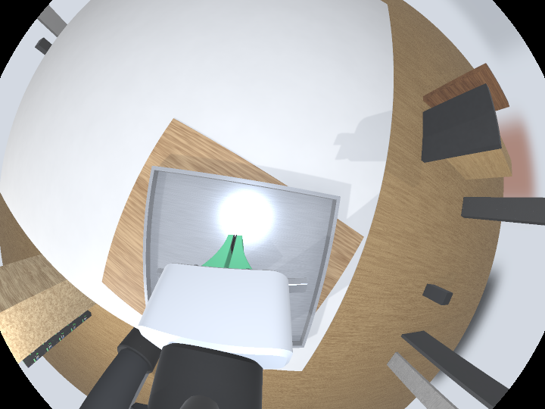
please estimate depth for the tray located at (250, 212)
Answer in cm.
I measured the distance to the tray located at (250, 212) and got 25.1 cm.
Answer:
25.1 cm
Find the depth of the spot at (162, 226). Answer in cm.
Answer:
Approximately 23.6 cm
